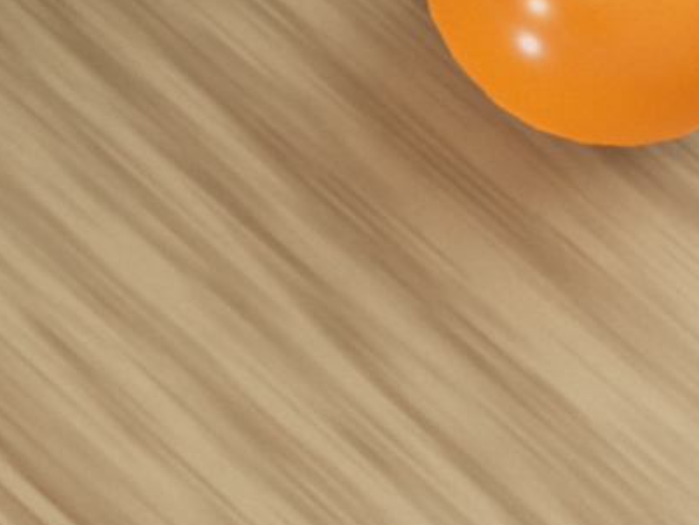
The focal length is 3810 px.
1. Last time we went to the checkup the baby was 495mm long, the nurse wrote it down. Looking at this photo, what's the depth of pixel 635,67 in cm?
73.3 cm
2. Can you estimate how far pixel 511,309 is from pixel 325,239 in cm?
4.1 cm
